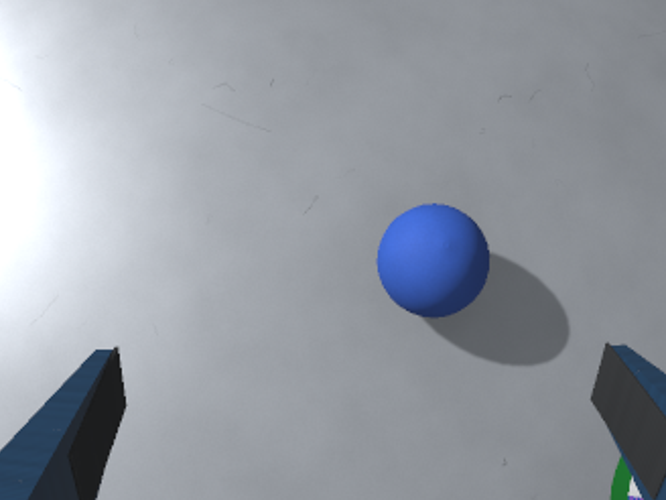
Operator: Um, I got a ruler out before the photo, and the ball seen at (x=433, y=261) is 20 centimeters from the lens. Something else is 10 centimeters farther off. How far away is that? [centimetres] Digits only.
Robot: 30
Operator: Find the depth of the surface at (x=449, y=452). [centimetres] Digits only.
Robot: 22.1
